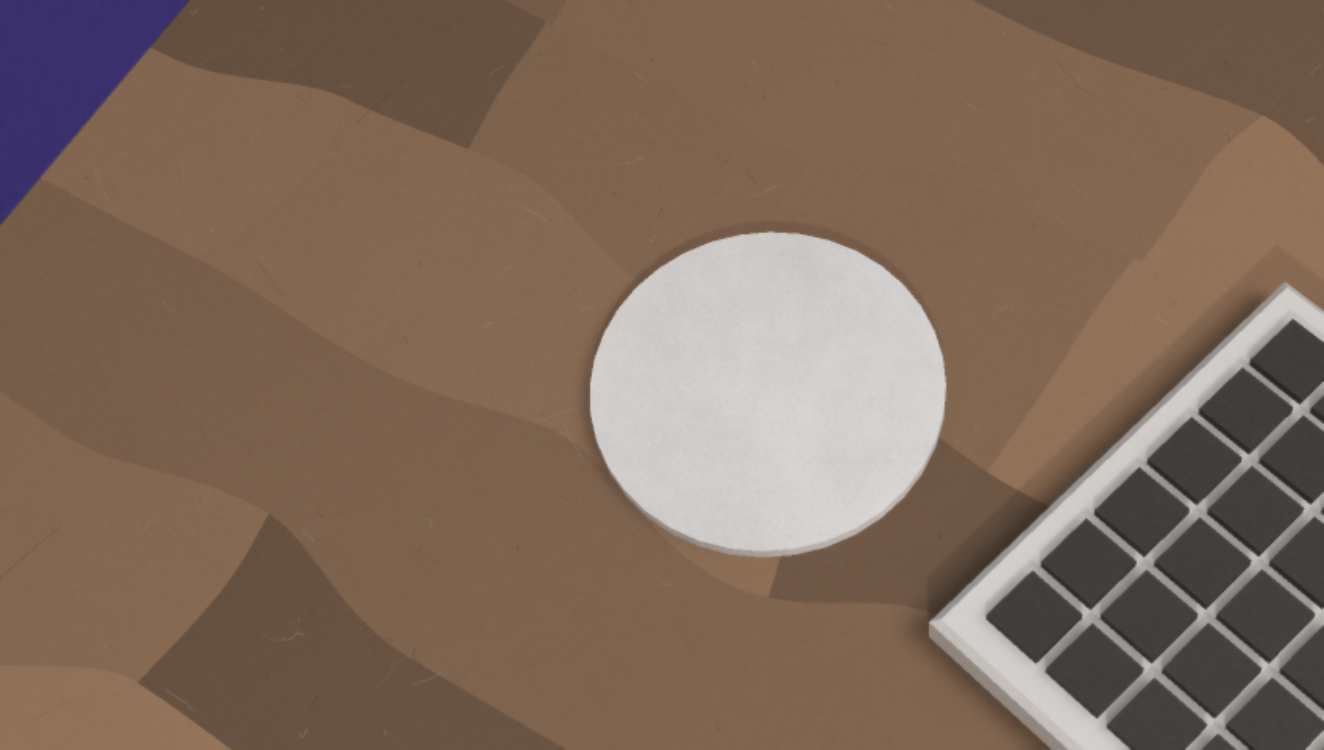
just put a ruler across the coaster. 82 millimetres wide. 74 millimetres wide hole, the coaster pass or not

No

